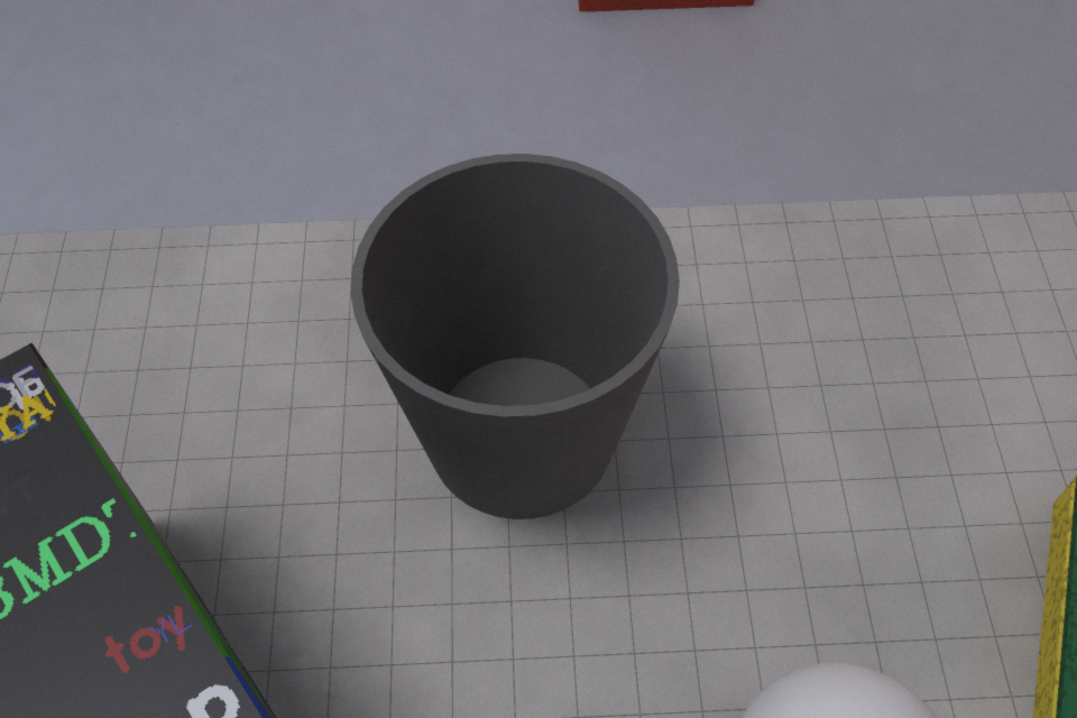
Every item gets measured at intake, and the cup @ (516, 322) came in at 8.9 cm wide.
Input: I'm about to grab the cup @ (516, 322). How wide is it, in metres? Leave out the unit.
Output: 0.089
